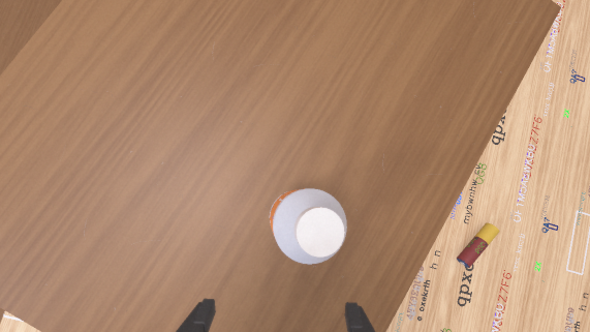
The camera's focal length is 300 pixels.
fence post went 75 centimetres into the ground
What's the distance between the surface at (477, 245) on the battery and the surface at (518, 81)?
Taking depth into account, the surface at (477, 245) on the battery and the surface at (518, 81) are 19.2 centimetres apart.
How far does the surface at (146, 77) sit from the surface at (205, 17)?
The direct distance between the surface at (205, 17) and the surface at (146, 77) works out to 8.5 centimetres.
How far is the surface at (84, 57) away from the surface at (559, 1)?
The Euclidean distance from the surface at (84, 57) to the surface at (559, 1) measures 52.7 centimetres.
